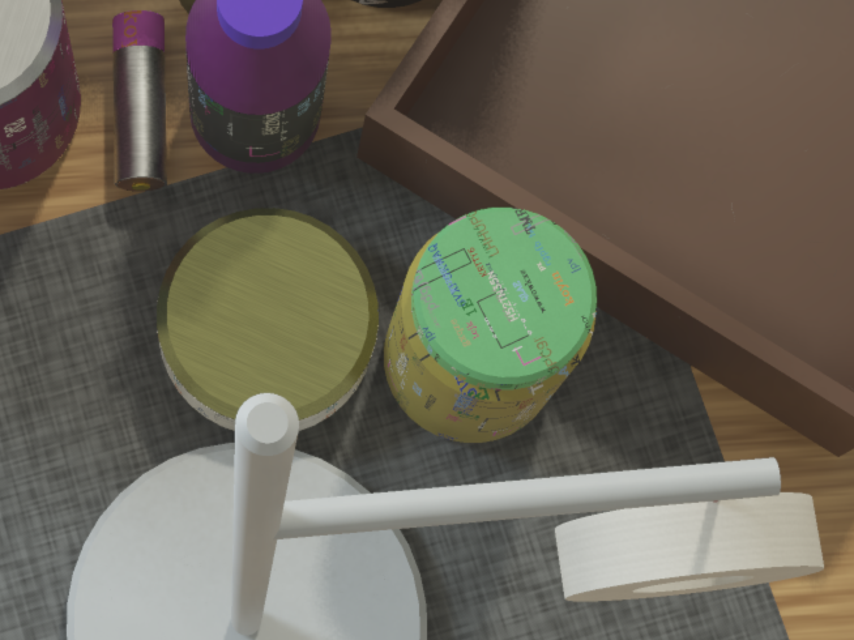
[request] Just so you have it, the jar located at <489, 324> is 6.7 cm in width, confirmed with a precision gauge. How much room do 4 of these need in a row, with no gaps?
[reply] 26.8 cm
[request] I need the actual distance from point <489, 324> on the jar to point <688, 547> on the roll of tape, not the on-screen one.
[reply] ~19.7 cm
